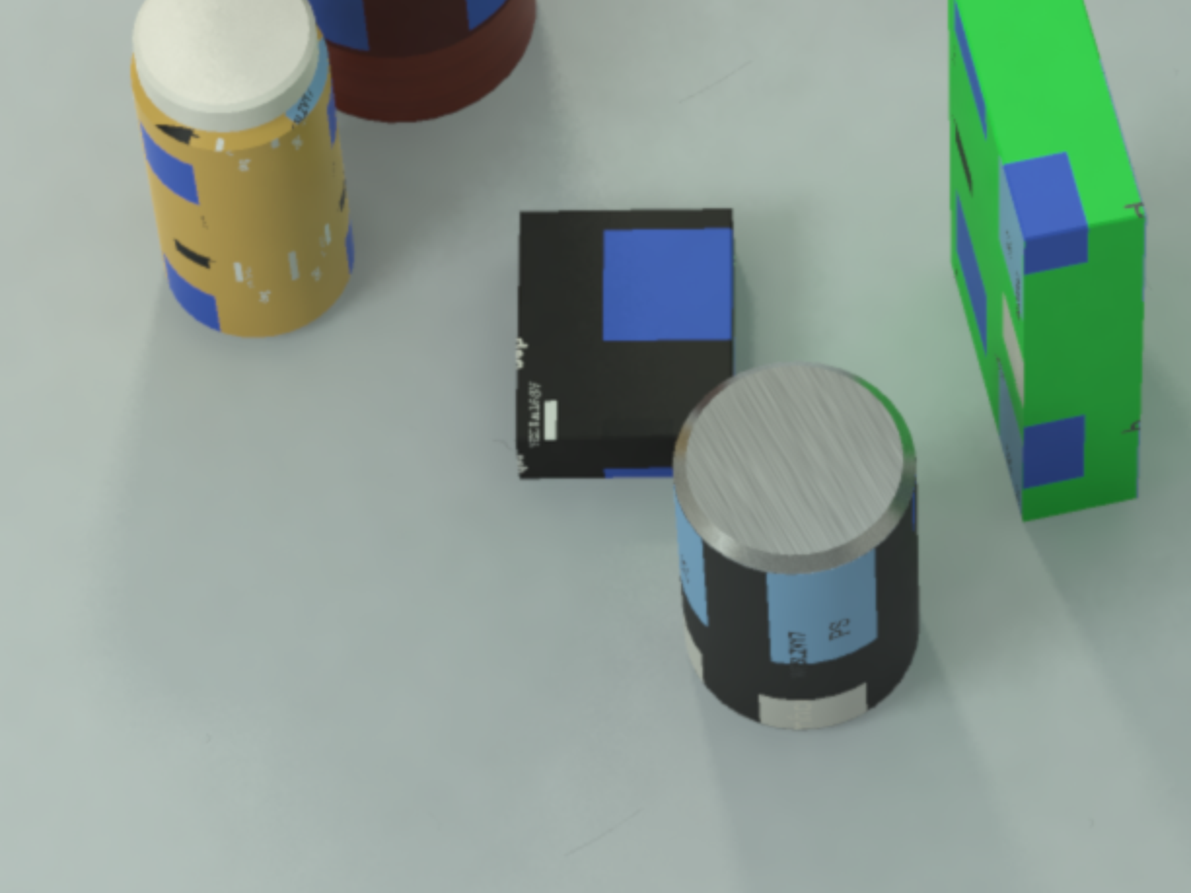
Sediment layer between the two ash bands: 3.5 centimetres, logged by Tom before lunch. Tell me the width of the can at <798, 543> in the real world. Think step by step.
Distance ≈ 235.7 cm
Opposite edges: (677, 548), (916, 543)
Size in pixels = √((916 - 677)² + (548 - 543)²) = 239 px
Focal length ≈ 7760 px
Physical size = distance · size in pixels / focal length = 235.7 · 239 / 7760 = 7.3 cm
